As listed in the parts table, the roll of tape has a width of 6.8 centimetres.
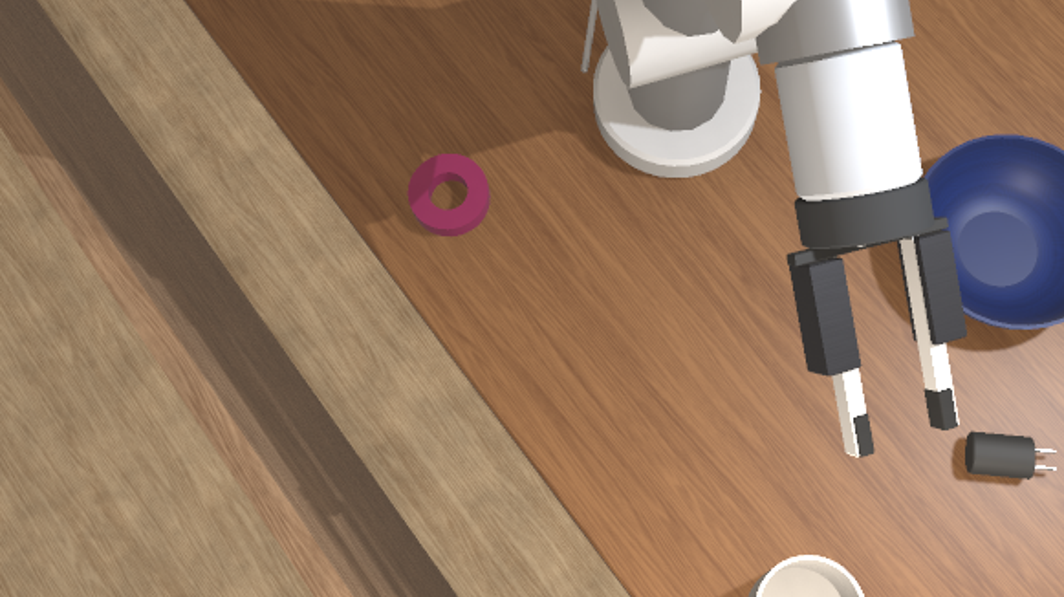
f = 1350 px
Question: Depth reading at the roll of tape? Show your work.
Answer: Actual span ≈ 6.8 cm (as stated)
Opposite edges: (409, 195), (489, 195)
Span in the image = 489 - 409 = 80 px
Distance from the camera = focal length × actual span / span in the image = 1350 × 6.8 / 80 = 114.8 cm
